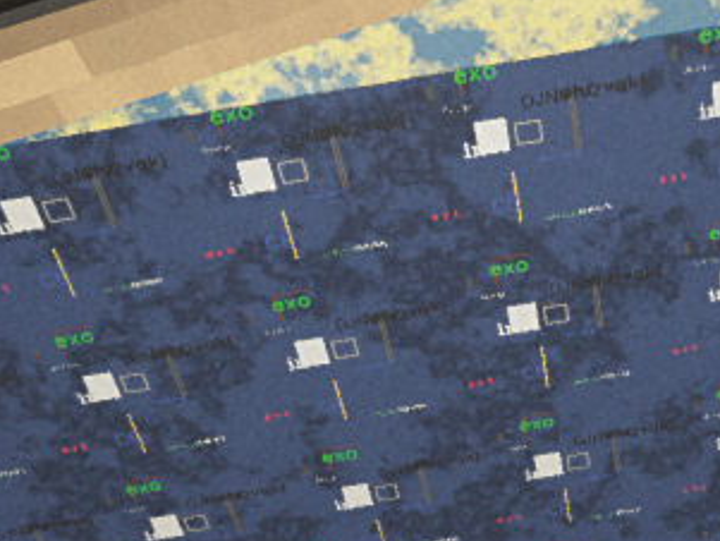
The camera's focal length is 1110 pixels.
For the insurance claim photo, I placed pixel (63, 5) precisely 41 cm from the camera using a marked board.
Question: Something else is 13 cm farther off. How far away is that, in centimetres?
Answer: 54 cm.

